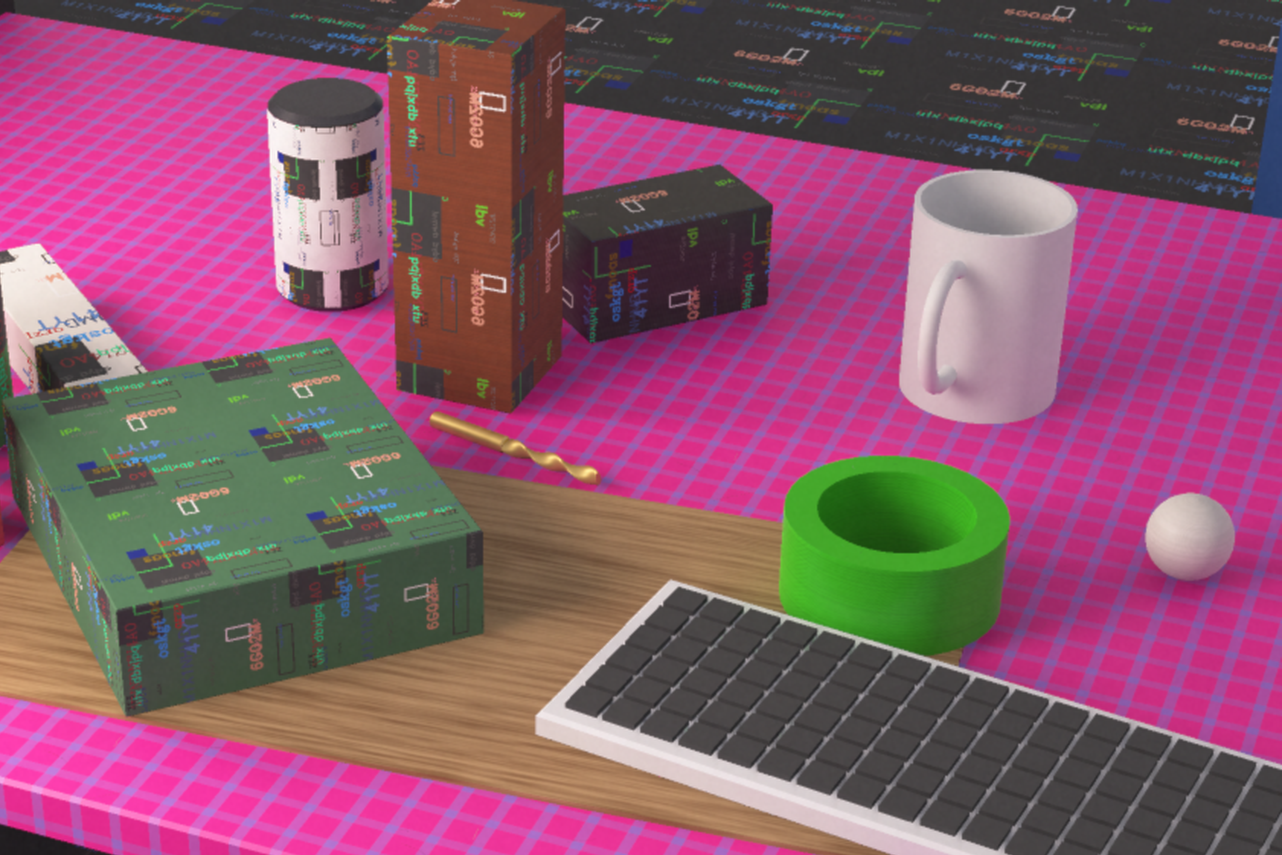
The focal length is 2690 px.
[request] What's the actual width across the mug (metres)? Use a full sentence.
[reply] The true width of the mug is 0.08 m.
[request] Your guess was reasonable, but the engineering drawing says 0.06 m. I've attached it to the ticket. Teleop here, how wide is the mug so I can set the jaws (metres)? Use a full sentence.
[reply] Width-wise, the mug comes in at 0.06 m.
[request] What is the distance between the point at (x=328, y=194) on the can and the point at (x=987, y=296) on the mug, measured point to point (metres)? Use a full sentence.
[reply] A straight line from the point at (x=328, y=194) on the can to the point at (x=987, y=296) on the mug would be 0.27 m long.
